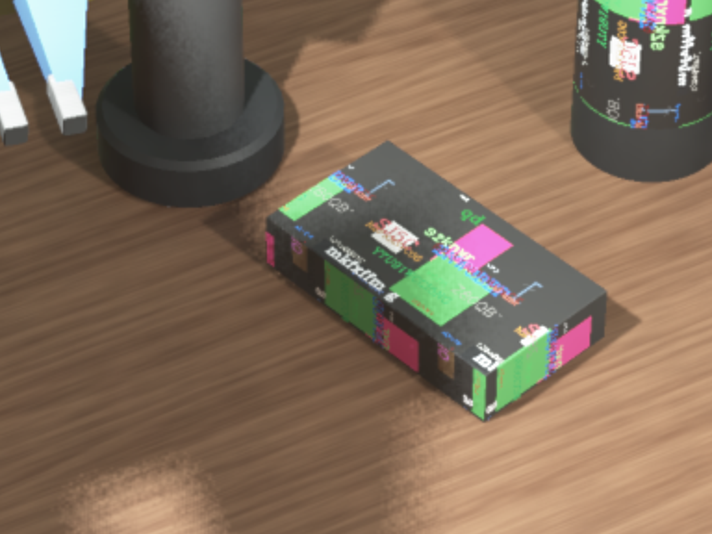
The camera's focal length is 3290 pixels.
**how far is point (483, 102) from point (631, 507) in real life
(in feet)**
1.1 feet.

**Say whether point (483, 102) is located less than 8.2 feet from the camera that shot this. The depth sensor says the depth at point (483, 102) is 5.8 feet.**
Yes.

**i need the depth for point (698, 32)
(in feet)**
5.4 feet.

